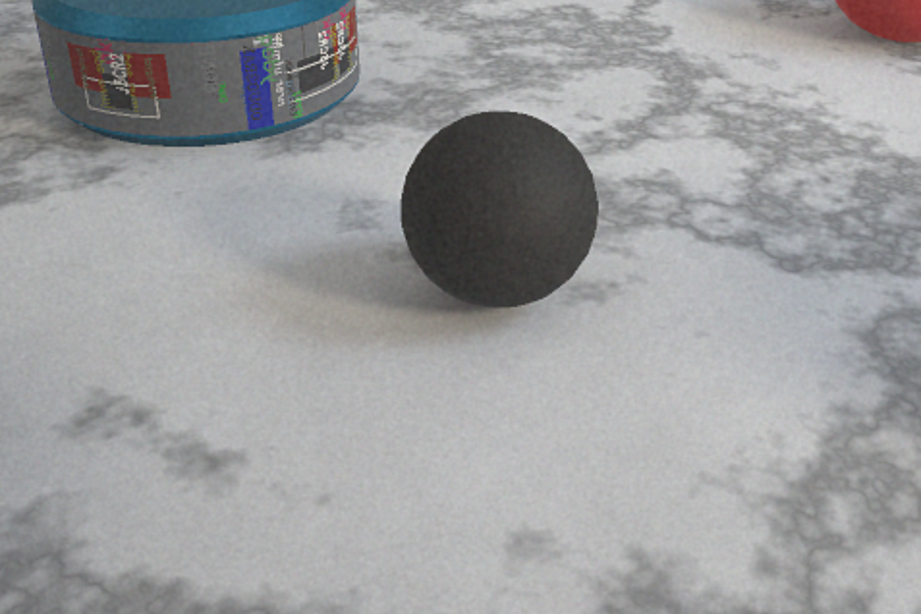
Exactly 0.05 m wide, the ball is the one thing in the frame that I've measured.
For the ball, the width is 0.05 m.
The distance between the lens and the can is 0.35 m.
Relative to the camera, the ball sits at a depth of 0.26 m.
